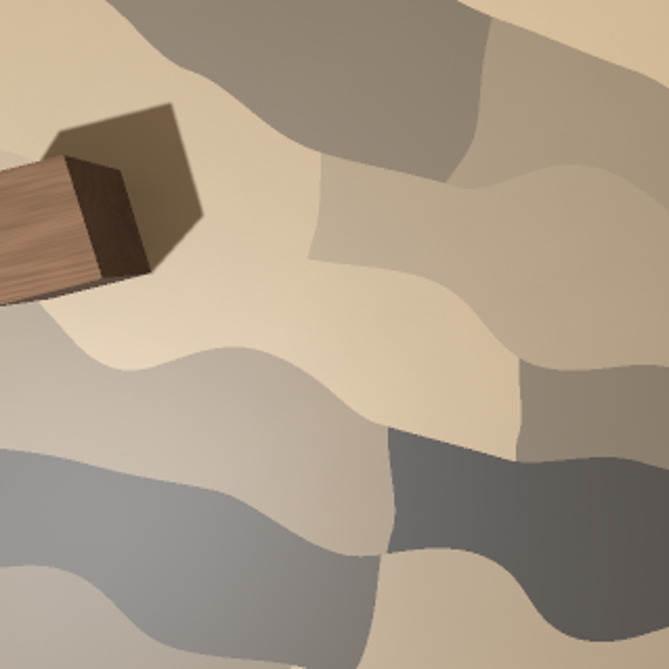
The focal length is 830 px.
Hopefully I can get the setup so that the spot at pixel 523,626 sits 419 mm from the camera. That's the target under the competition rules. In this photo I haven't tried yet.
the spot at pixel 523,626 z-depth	228 mm
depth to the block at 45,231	189 mm
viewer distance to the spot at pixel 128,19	219 mm
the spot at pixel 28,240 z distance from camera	190 mm
